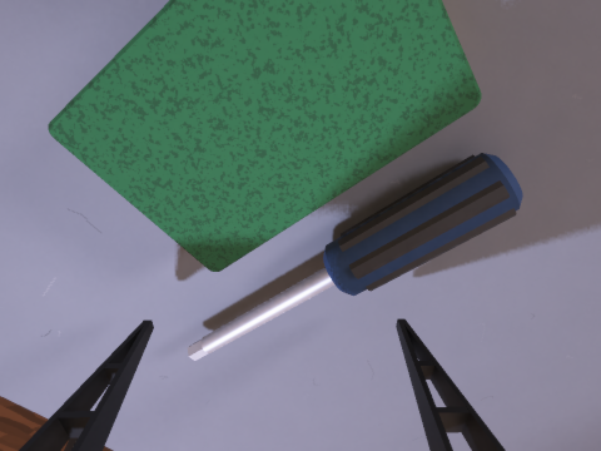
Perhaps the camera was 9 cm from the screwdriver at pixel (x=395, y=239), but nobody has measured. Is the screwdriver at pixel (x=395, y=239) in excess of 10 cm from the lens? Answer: yep
